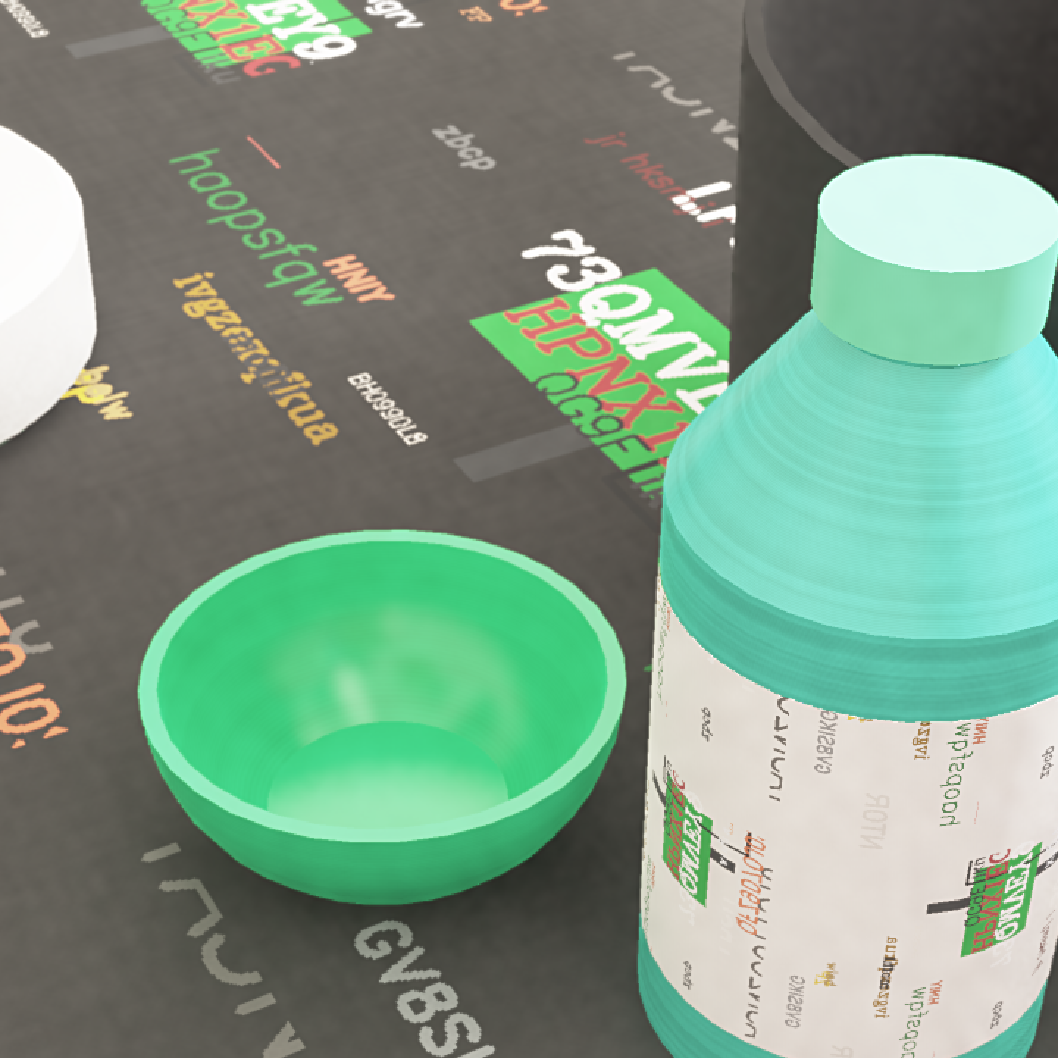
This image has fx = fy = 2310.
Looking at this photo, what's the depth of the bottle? about 29.4 cm
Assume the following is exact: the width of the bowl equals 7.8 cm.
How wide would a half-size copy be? 3.9 cm
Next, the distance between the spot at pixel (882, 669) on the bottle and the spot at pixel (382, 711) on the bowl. about 14.5 cm
